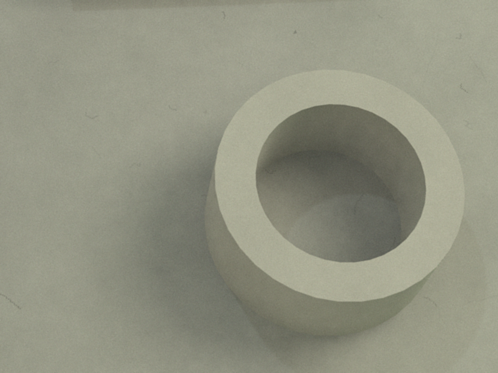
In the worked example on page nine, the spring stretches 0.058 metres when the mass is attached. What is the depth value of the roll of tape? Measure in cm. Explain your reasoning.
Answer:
Real span ≈ 11.0 cm
Endpoints: (227, 127), (430, 275)
Span in pixels = √((430 - 227)² + (275 - 127)²) = 251 px
Focal length ≈ 1290 px
Depth = focal length · real span / span in pixels = 1290 · 11.0 / 251 = 56.5 cm
